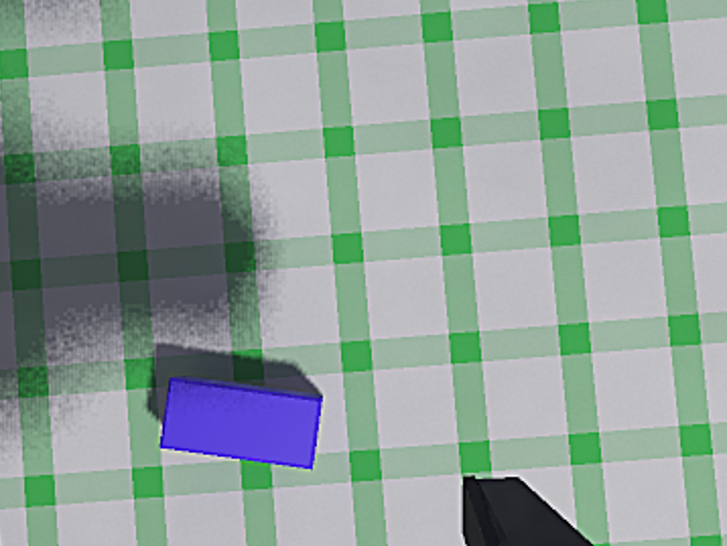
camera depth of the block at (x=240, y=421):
23.8 centimeters.
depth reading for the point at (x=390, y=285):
26.8 centimeters.
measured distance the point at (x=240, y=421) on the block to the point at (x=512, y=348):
7.8 centimeters.
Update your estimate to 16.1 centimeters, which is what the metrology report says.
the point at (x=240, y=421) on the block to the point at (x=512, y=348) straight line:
16.1 centimeters.
